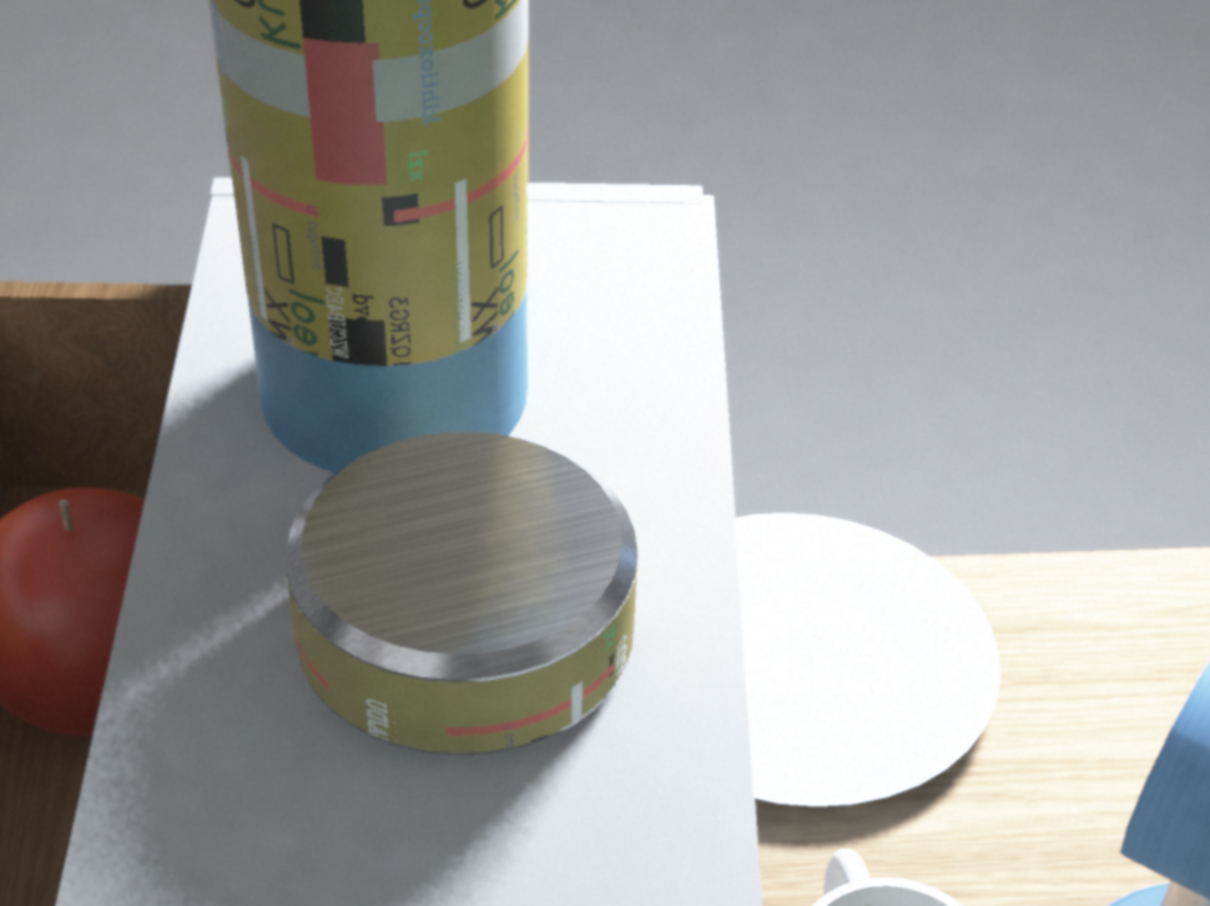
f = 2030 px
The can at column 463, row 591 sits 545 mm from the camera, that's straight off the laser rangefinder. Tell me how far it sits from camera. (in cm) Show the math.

Depth = 54.5 cm (from the question)
There's nothing to calculate: the depth is 54.5 cm.
